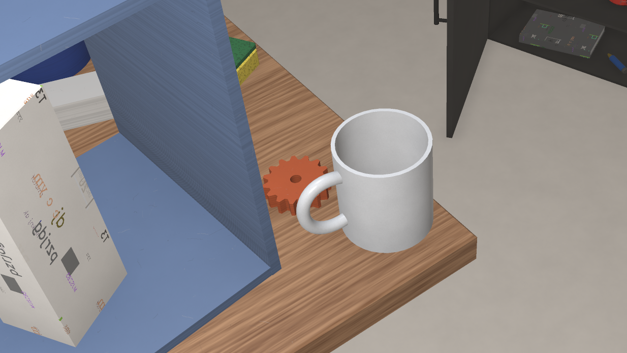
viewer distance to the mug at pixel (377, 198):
0.564 meters.
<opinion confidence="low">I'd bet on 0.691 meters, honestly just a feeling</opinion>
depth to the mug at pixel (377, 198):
0.564 meters.
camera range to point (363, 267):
0.598 meters.
